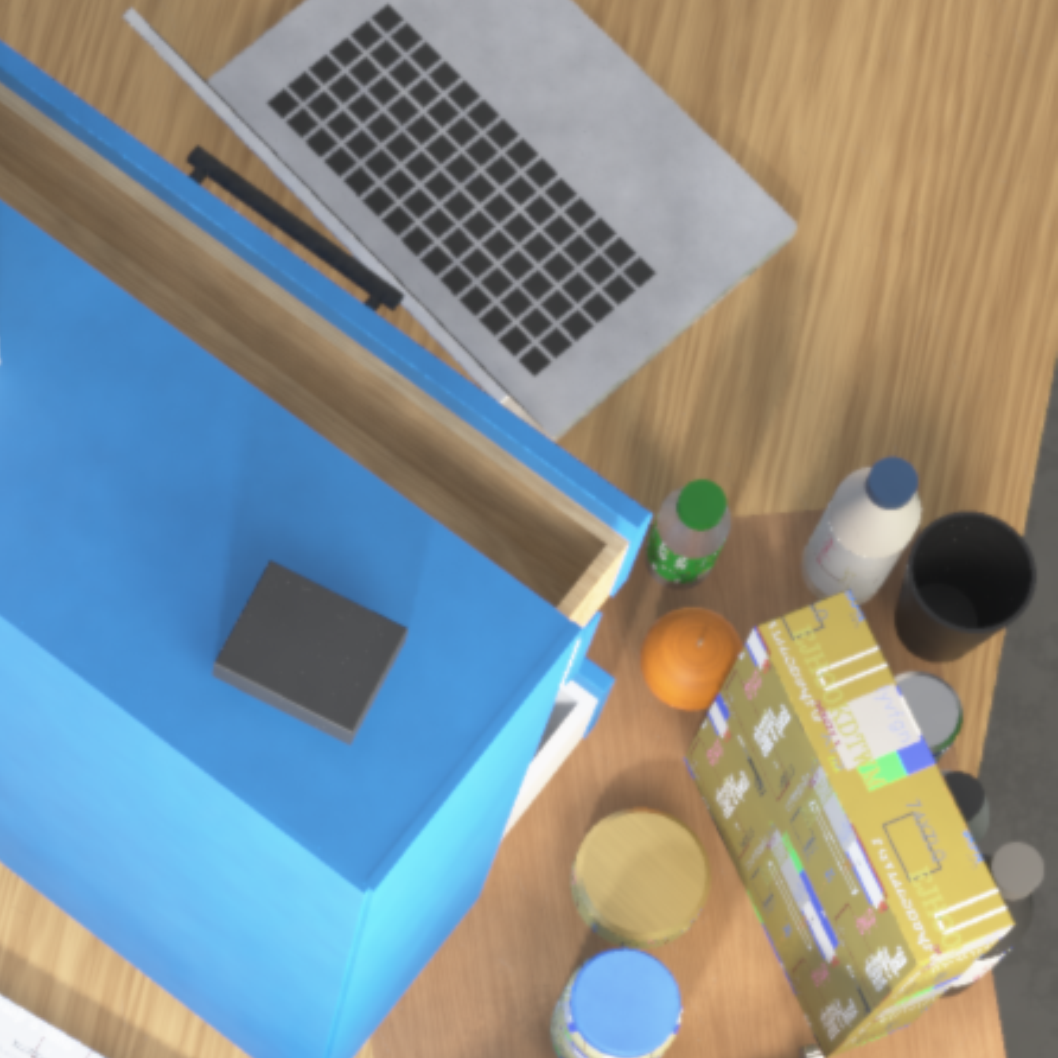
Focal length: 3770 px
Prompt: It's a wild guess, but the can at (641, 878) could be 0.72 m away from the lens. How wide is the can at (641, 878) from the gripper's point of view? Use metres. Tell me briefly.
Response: The can at (641, 878) has a width of 0.09 m.

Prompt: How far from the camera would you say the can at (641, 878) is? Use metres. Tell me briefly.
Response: The camera is separated from the can at (641, 878) by 2.35 m.

